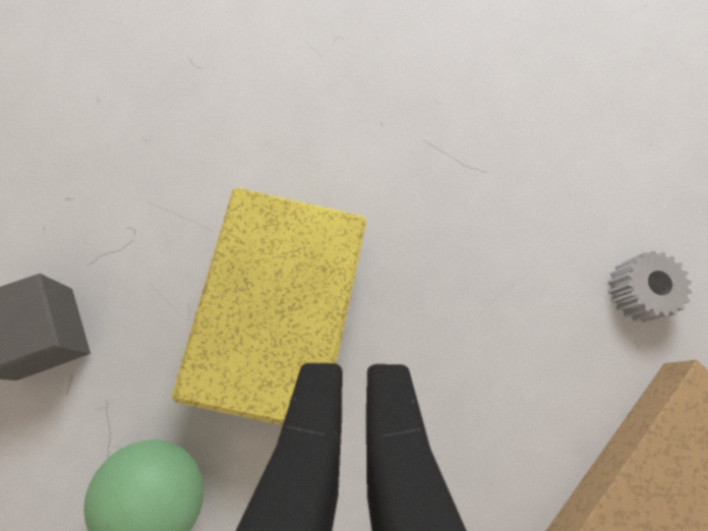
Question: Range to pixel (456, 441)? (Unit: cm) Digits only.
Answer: 23.4

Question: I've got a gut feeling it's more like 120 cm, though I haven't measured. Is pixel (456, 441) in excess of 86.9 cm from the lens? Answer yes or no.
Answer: no

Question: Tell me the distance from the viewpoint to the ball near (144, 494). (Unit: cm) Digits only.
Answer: 18

